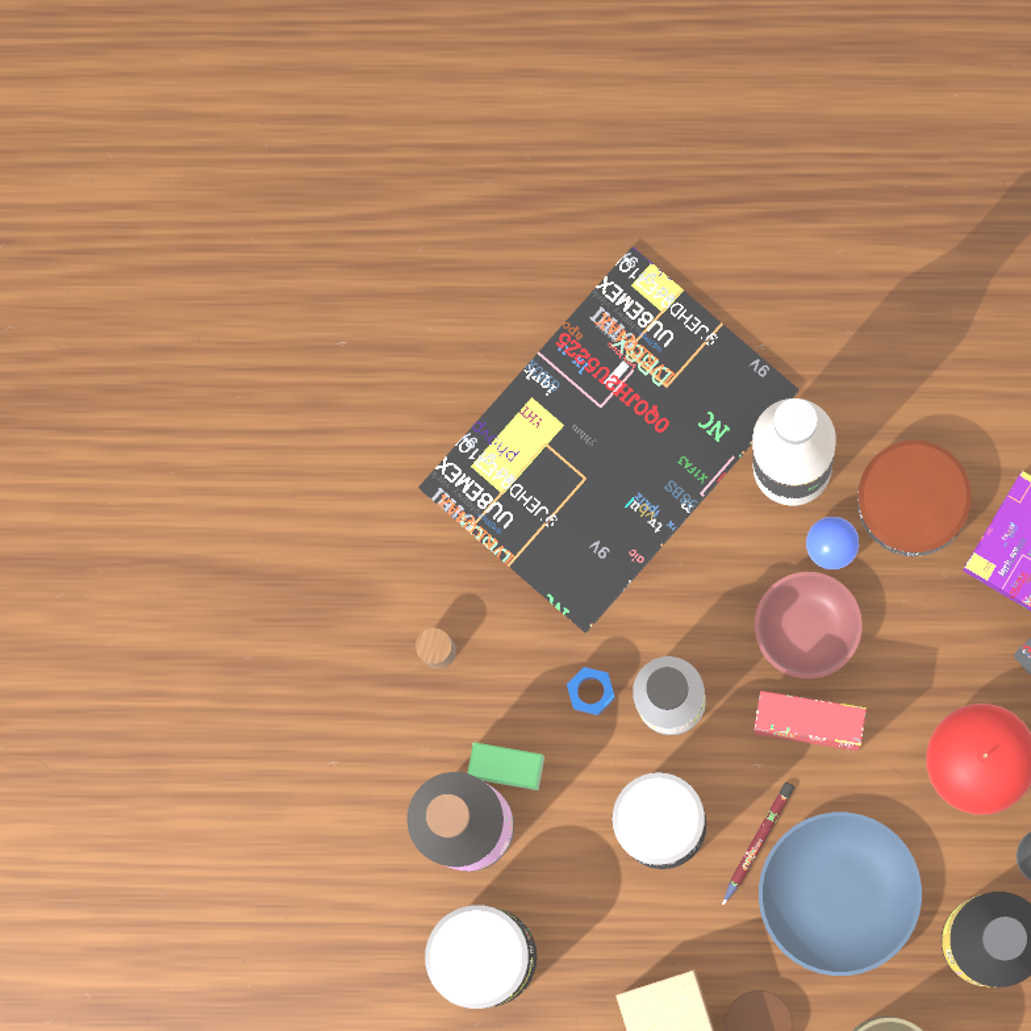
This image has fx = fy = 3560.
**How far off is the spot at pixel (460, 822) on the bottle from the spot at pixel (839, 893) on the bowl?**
0.33 m

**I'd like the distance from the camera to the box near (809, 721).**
2.6 m

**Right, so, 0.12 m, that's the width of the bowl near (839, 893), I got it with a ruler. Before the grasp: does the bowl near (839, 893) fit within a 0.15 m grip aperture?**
yep

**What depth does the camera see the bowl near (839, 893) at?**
2.66 m

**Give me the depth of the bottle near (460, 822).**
2.48 m

